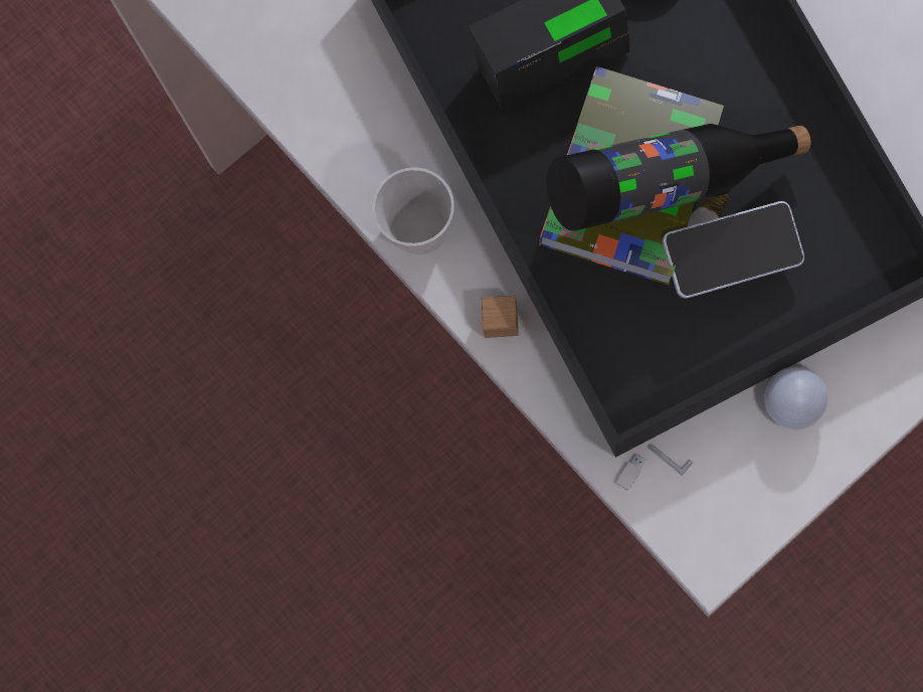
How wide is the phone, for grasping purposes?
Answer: 0.07 m
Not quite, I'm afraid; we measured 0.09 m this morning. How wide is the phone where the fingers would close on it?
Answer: 0.09 m
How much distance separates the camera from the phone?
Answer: 2.89 m
